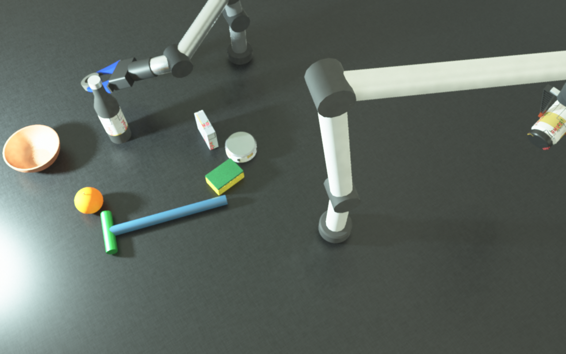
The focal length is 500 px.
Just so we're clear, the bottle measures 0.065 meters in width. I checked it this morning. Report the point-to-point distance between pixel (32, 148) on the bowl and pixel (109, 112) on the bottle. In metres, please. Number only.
0.317

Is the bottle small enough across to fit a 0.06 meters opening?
no

